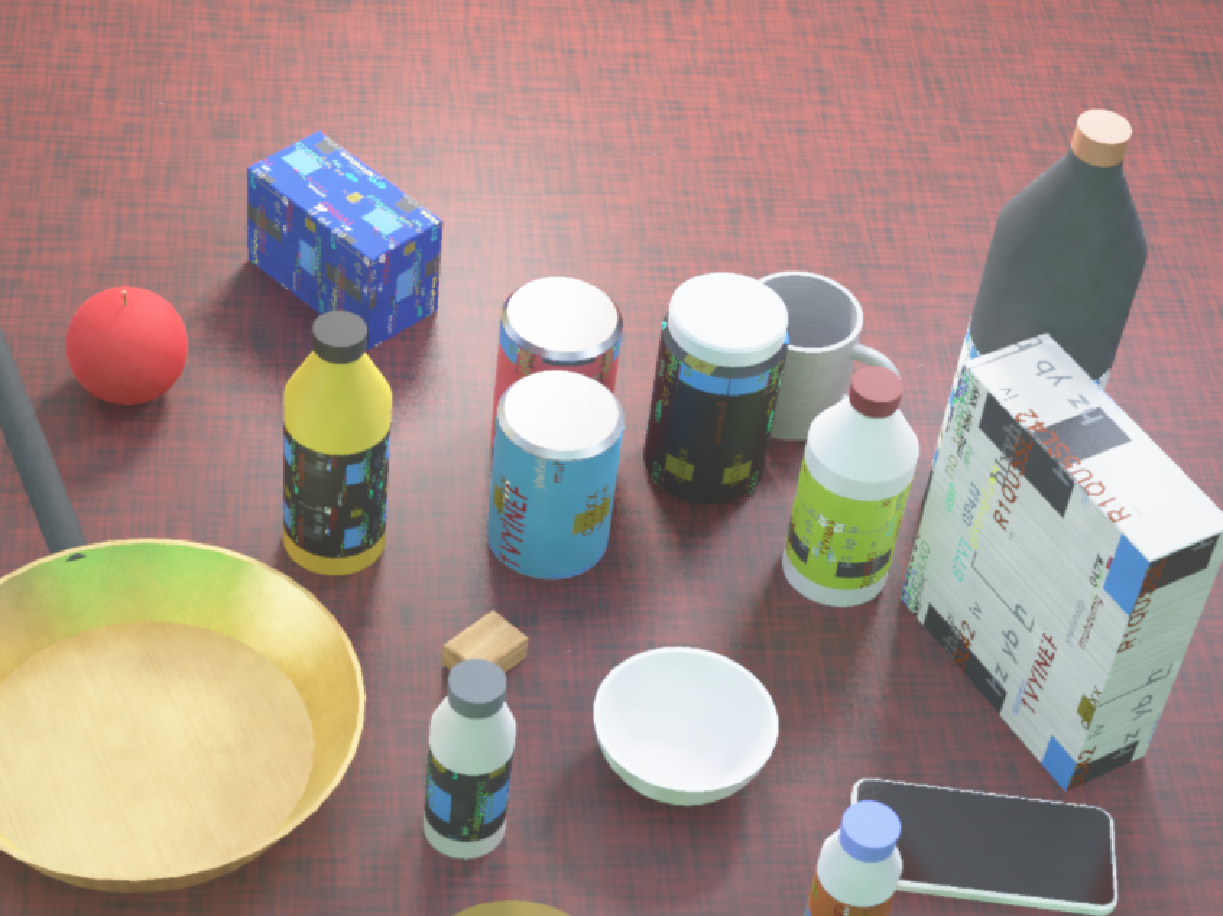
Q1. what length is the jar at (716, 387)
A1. Roughly 0.14 m

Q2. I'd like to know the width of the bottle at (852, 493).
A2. Roughly 0.06 m

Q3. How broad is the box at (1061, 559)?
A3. Roughly 0.19 m

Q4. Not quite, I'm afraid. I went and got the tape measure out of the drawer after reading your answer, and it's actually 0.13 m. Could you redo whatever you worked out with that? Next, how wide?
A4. 0.13 m

